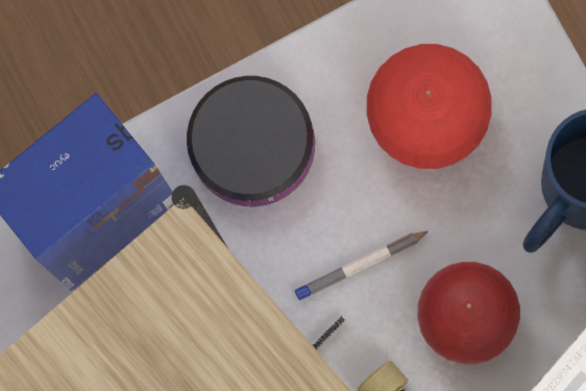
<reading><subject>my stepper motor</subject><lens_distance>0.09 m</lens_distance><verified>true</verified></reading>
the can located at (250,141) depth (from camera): 1.87 m.
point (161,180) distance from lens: 1.8 m.
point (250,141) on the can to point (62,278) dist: 0.16 m.
